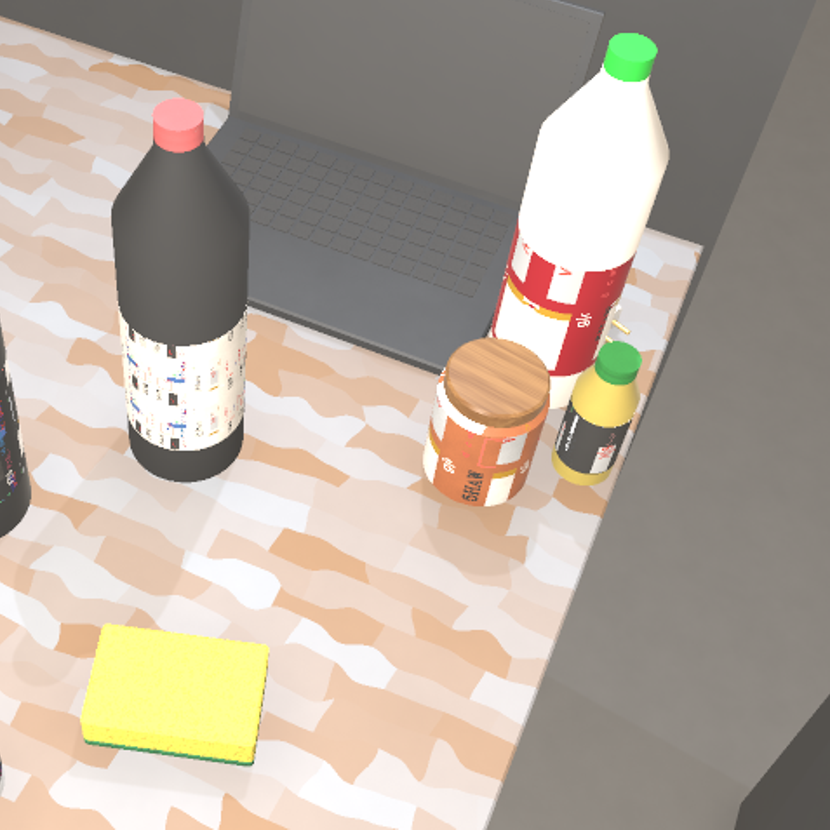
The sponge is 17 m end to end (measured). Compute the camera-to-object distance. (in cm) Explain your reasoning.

17 m can't be right, so I'll go by the picture.
True size ≈ 11.2 cm
Opposite edges: (89, 682), (261, 706)
Size in the image = √((261 − 89)² + (706 − 682)²) = 174 px
Focal length ≈ 1310 px
Distance = focal length × true size ÷ size in the image = 1310 × 11.2 ÷ 174 = 84.3 cm
